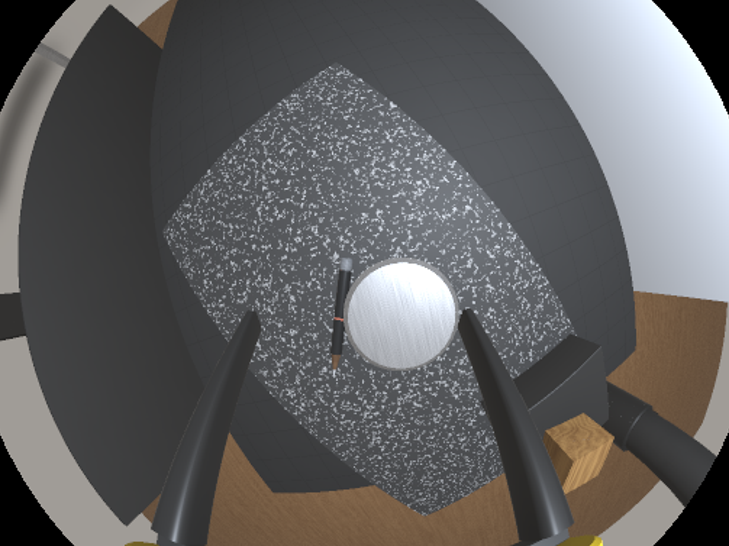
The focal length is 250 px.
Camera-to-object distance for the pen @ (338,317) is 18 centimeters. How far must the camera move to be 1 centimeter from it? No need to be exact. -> 17 centimeters
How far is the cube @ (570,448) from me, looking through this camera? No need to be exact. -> approximately 10 centimeters
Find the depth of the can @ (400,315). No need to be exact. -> approximately 15 centimeters
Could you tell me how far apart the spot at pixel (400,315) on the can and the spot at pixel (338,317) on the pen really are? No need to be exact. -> approximately 5 centimeters
